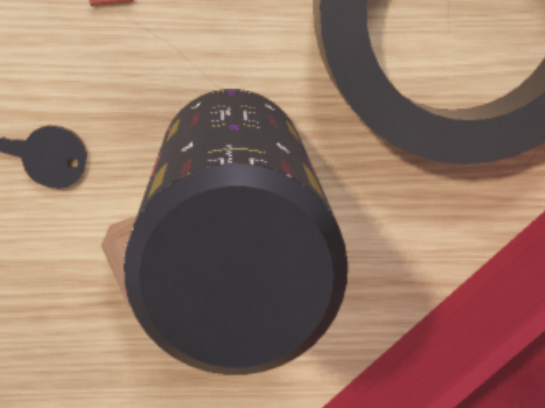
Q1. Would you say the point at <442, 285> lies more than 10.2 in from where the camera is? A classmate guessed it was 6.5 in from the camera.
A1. yes

